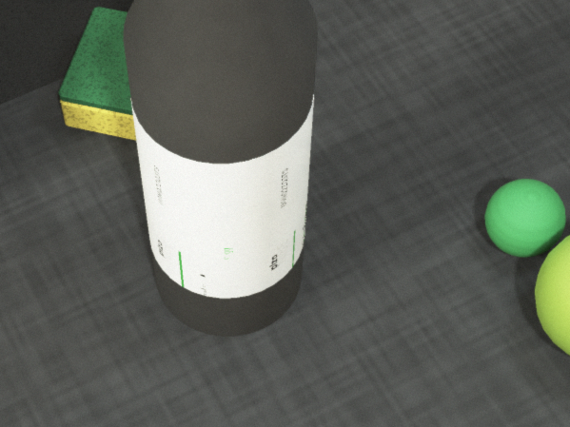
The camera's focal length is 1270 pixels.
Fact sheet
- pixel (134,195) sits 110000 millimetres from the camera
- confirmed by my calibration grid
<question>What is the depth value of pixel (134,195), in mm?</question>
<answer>110000 millimetres can't be right. It looks like about 680 millimetres.</answer>
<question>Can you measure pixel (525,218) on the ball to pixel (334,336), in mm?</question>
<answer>~110 millimetres</answer>
